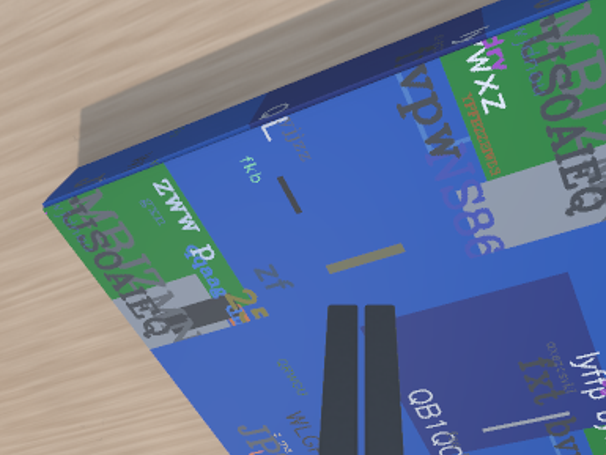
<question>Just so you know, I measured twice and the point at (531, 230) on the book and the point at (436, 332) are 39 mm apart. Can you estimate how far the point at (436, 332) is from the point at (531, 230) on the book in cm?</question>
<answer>3.9 centimetres</answer>
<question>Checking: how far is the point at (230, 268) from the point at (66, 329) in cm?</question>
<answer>About 8.2 centimetres</answer>
